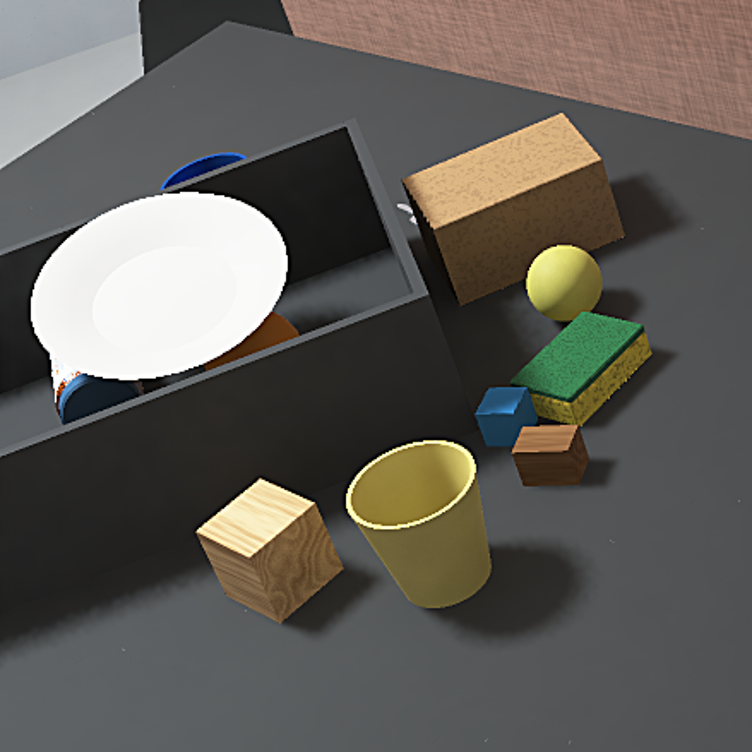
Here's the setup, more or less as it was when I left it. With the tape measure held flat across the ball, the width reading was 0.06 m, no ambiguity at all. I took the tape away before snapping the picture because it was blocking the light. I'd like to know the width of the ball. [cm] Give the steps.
True size = 6.0 cm (given)
So the width is 6.0 cm.
